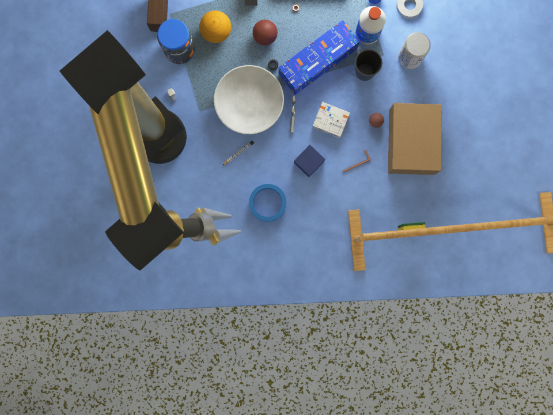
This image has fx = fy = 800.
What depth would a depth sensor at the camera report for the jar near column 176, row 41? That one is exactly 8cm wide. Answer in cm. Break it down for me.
True size: about 8.0 cm, as given
Endpoints: (161, 48), (190, 34)
Size in the image = sqrt((190 - 161)^2 + (48 - 34)^2) = 32 px
Distance = focal length * true size / size in the image = 800 * 8.0 / 32 = 200.0 cm
